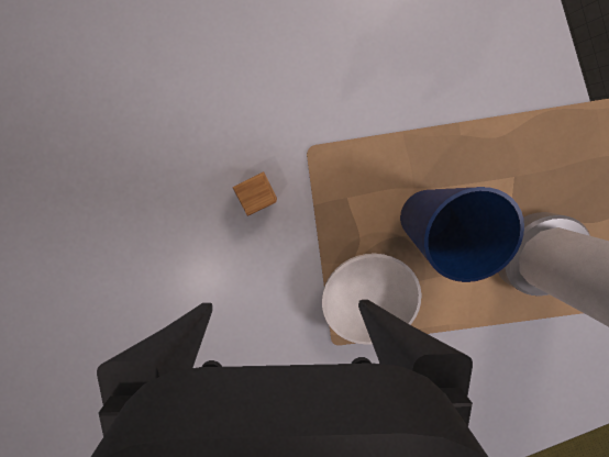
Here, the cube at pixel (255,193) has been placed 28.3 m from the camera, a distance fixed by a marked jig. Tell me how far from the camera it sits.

28.3 m can't be right. It looks like about 28.3 cm.

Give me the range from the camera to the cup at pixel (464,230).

30.3 cm

